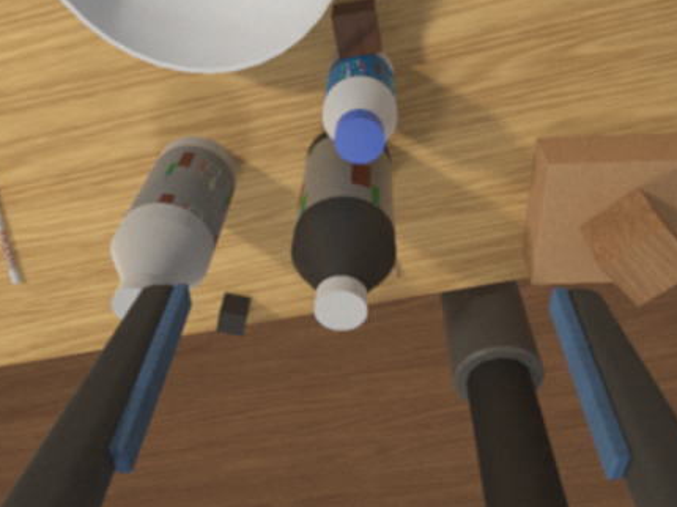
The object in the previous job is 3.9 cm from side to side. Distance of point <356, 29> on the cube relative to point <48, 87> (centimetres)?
23.7
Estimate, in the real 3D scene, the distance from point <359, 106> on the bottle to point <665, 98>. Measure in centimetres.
24.6
